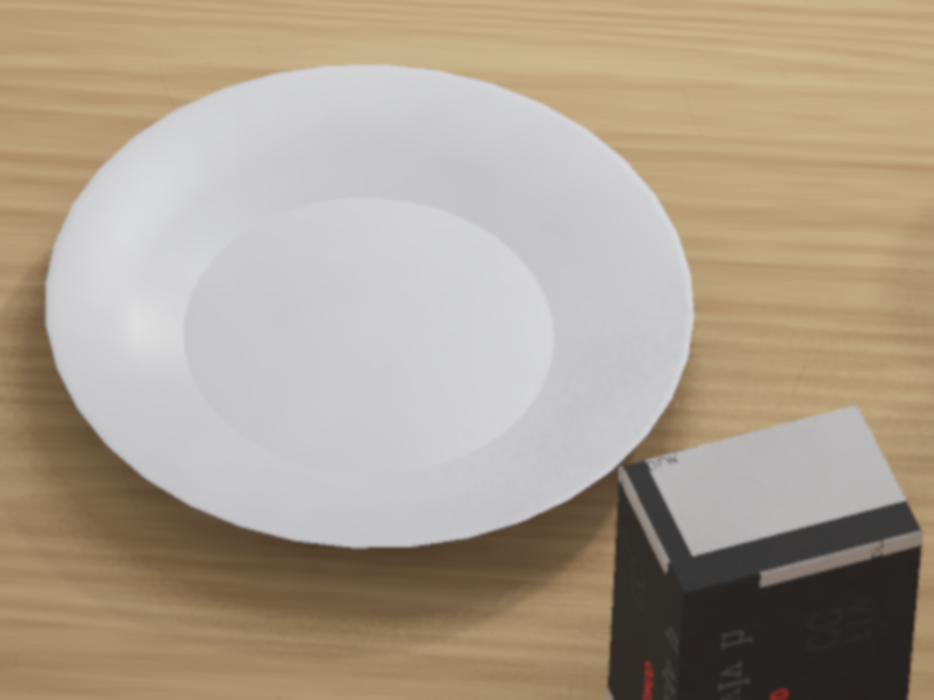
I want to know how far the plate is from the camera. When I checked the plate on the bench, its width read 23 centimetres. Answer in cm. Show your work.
True size ≈ 23.0 cm (given)
Edges: (48, 305), (691, 305)
Size in the image = 691 − 48 = 643 px
Focal length ≈ 9540 px
Distance = focal length × true size ÷ size in the image = 9540 × 23.0 ÷ 643 = 341.2 cm
